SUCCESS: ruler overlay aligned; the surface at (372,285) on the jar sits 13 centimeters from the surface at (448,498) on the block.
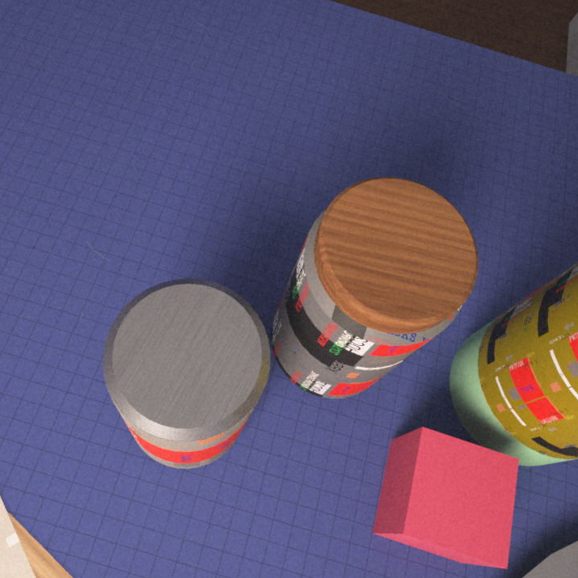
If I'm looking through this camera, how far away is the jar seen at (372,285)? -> 24.1 centimeters
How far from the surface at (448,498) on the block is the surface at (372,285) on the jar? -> 13 centimeters
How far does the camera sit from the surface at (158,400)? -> 22.9 centimeters
